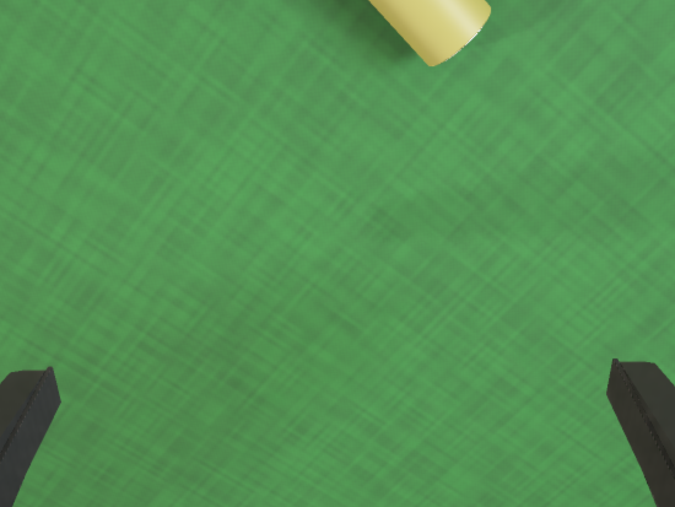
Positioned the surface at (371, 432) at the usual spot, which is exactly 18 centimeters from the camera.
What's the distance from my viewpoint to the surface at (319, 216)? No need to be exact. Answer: 16 centimeters
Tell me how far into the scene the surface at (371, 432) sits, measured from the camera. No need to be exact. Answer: 18 centimeters
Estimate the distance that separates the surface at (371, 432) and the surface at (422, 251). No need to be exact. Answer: 5 centimeters
